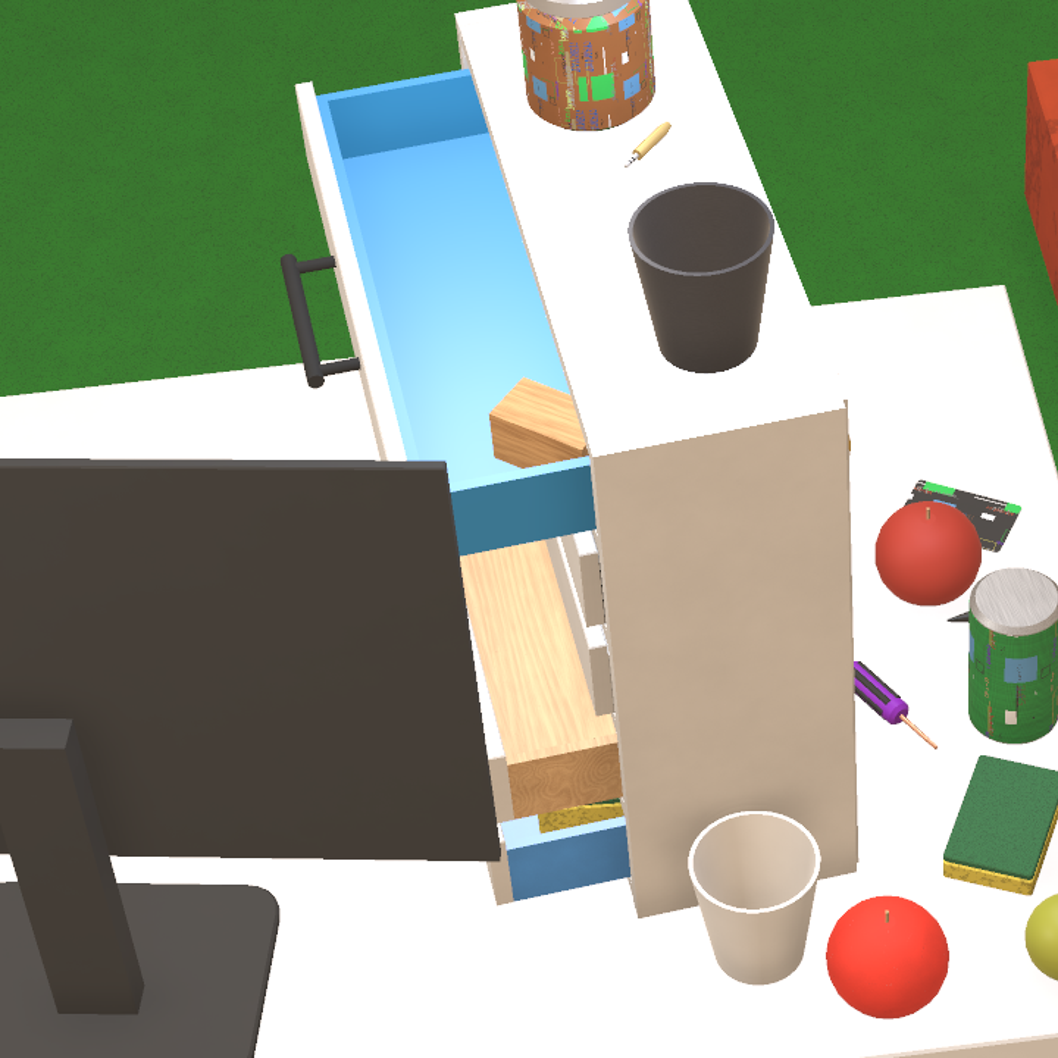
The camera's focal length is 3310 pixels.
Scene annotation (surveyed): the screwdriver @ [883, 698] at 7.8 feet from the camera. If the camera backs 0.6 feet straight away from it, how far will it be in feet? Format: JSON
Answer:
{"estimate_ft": 8.4}
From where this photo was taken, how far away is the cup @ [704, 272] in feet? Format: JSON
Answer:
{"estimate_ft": 6.4}
